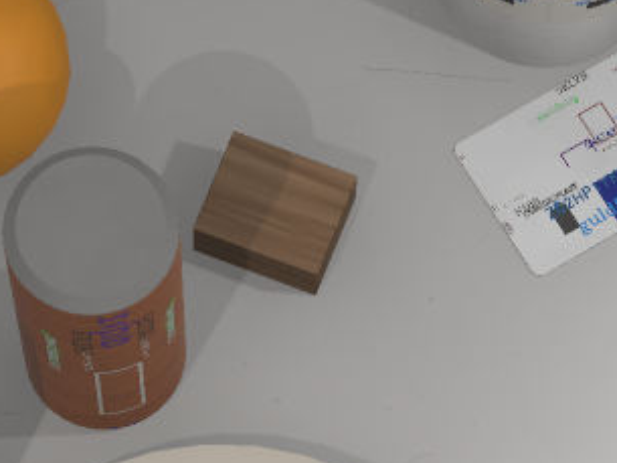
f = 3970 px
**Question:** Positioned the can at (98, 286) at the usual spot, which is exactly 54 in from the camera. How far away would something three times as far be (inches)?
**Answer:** It works out to 162 in.

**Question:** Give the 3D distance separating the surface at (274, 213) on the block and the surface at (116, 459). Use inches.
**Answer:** Straight line: 4.4 in.

